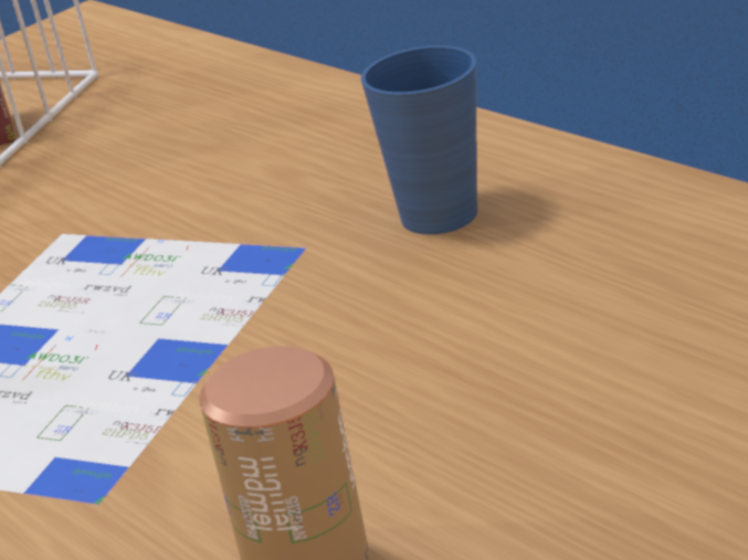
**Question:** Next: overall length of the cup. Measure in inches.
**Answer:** 5 inches

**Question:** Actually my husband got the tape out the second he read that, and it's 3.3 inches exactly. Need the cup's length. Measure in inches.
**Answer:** 3.3 inches

